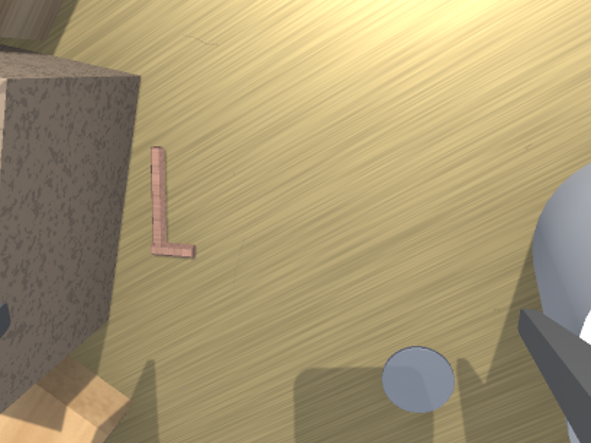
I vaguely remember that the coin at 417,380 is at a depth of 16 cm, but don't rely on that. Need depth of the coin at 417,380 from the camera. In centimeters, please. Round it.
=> 20 cm
